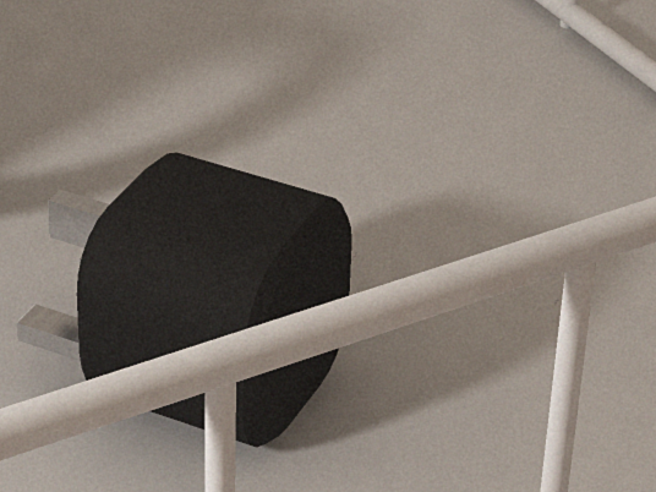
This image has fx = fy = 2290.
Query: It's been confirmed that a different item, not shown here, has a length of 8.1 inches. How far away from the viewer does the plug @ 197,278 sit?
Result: Roughly 14.9 inches
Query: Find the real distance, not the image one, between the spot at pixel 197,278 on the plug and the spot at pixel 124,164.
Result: Roughly 3.8 inches
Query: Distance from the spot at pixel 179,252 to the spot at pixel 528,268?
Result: Roughly 5 inches
